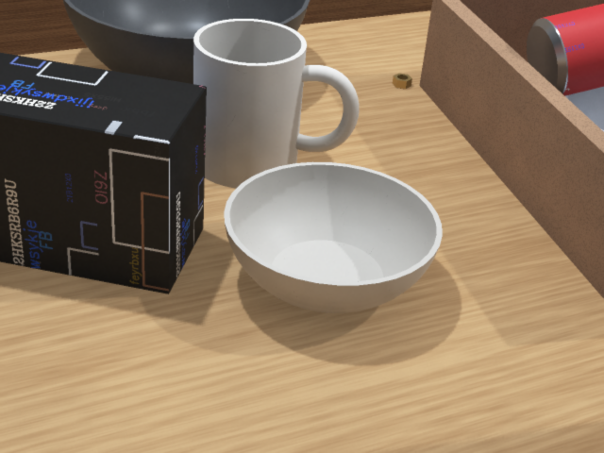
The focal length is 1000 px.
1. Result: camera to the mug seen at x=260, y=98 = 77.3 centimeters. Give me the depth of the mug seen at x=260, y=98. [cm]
77.3 centimeters
